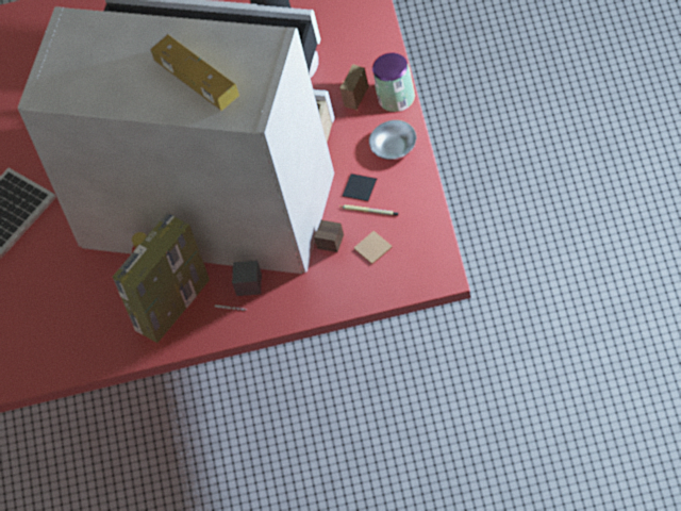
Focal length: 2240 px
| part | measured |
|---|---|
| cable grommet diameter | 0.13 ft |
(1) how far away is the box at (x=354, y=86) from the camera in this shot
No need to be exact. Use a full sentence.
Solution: The camera is separated from the box at (x=354, y=86) by 15 ft.
